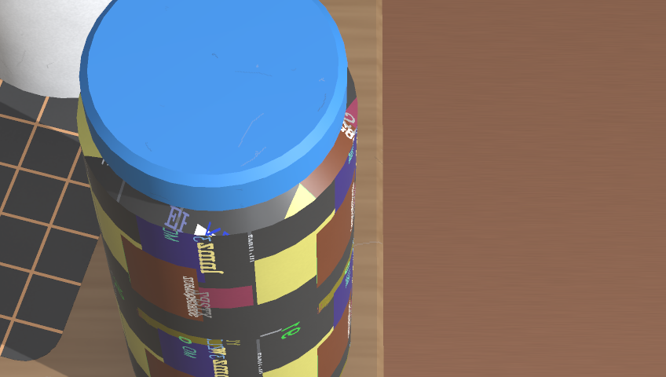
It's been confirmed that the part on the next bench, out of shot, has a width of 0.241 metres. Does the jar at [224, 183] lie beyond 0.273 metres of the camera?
Yes
